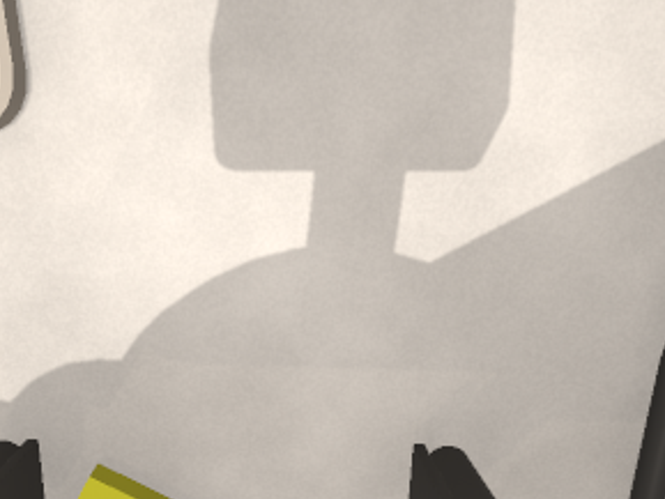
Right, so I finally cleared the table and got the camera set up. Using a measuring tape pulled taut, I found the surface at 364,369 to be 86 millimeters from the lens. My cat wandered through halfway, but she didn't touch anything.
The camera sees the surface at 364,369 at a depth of 86 millimeters.
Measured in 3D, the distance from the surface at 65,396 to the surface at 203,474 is 26 millimeters.
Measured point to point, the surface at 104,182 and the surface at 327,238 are 34 millimeters apart.
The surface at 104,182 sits 79 millimeters from the camera.
